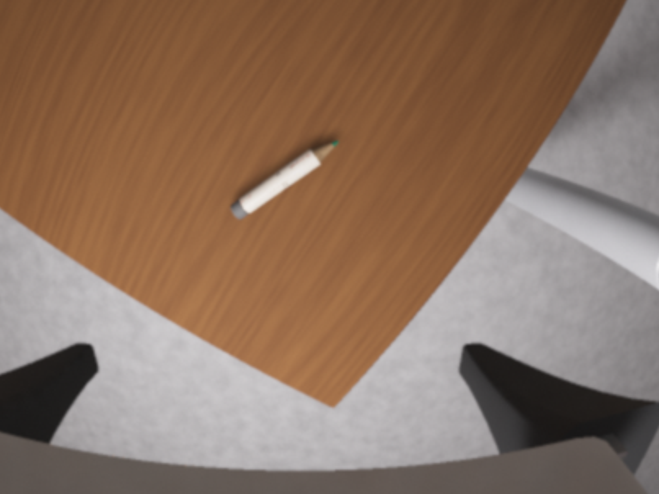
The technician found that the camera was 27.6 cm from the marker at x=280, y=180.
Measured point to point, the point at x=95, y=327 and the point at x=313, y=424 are 71.9 cm apart.
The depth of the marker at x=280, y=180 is 27.6 cm.
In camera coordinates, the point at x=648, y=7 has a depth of 77.2 cm.
